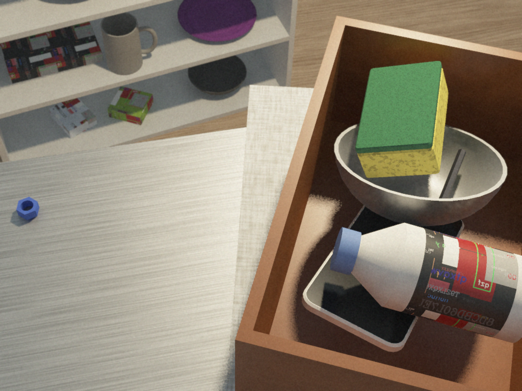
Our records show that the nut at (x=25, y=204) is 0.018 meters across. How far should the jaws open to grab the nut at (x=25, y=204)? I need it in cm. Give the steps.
Real size = 1.8 cm (your figure)
So the width is 1.8 cm.
